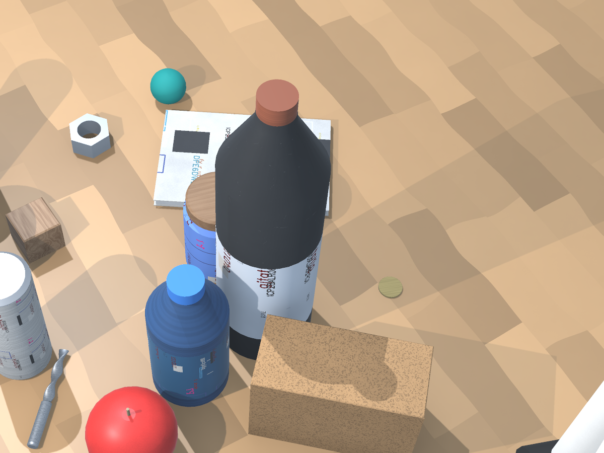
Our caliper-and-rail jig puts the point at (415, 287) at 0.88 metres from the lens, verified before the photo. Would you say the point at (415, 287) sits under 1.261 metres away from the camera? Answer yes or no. yes
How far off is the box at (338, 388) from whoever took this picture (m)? The camera is 0.727 metres from the box at (338, 388).
